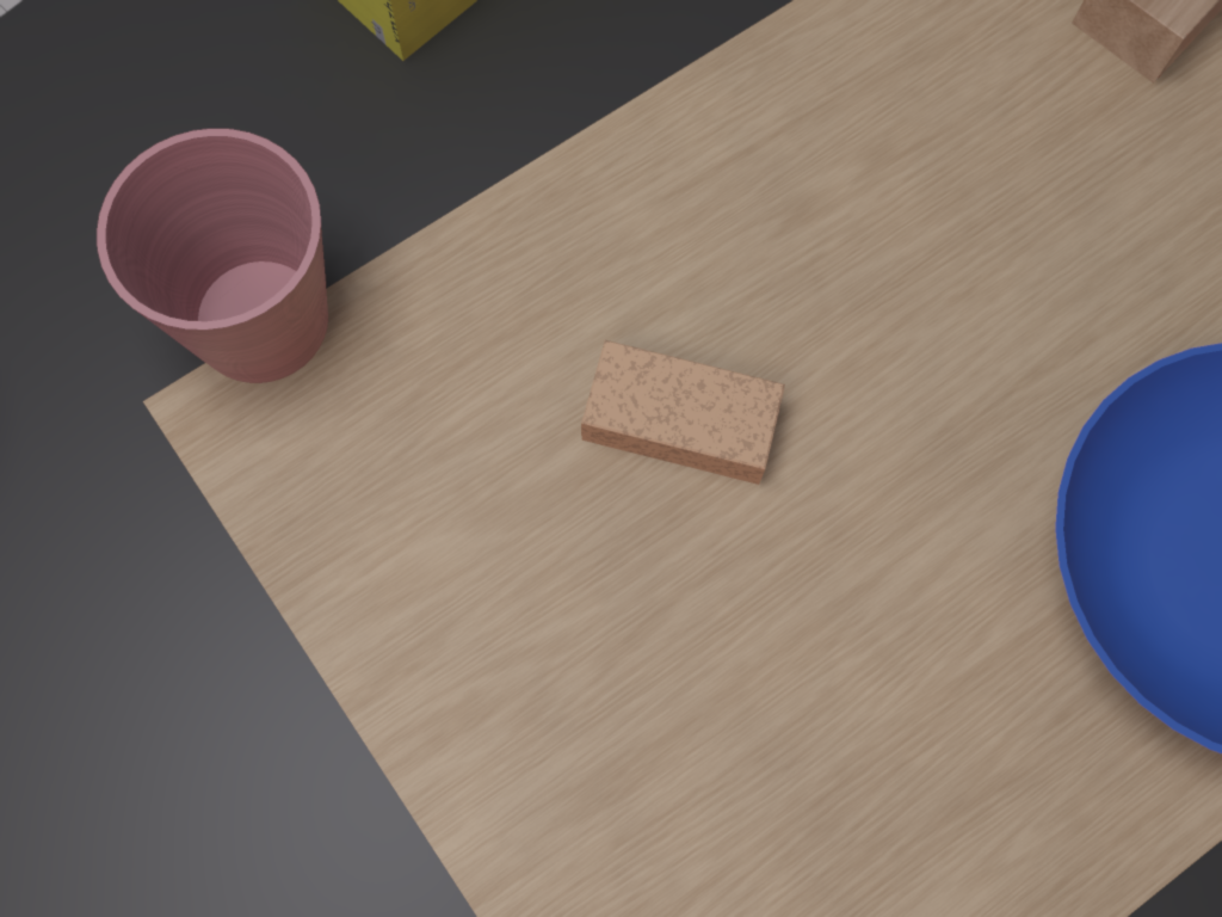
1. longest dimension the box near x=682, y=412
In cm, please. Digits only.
7.4
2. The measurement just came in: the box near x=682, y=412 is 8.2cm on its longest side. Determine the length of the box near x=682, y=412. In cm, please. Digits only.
8.2
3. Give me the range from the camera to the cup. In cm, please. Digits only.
65.4
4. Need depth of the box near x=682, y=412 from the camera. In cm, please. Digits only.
62.8
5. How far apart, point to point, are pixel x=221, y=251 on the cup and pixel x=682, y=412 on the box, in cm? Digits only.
22.3
